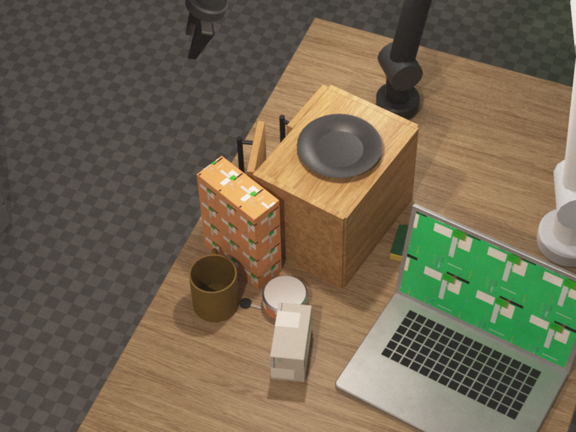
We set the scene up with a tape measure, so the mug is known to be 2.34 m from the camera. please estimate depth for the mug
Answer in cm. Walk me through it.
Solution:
Distance = 234.0 cm (your figure)
No estimate is needed, so the answer is 234.0 cm.
